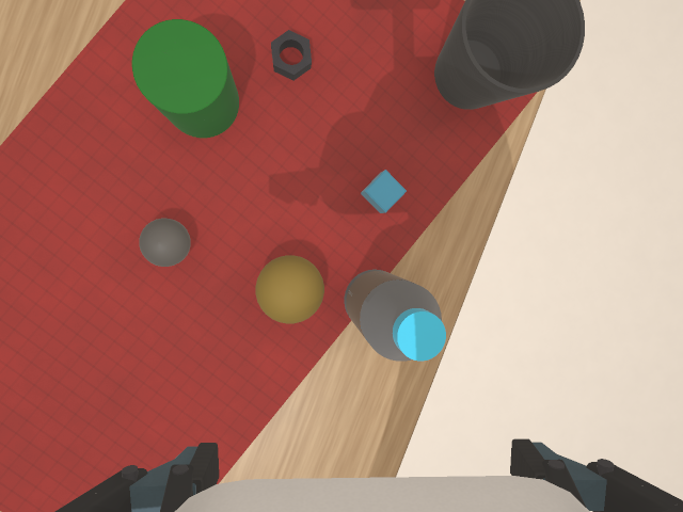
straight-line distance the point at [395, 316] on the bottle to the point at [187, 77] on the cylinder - 8.3 in
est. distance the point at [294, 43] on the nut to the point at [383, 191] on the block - 5.8 in
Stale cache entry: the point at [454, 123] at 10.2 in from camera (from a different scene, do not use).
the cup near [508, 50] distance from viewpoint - 16.7 in
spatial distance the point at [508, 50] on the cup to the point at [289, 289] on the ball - 11 in
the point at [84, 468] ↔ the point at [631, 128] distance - 58.8 in
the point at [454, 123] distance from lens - 17.4 in
